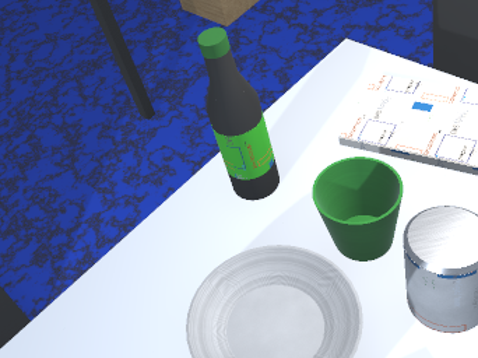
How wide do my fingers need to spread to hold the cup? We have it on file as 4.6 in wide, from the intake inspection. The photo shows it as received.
4.6 in
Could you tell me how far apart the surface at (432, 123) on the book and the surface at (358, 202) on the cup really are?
8 in
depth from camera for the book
41.5 in
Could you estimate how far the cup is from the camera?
38.6 in
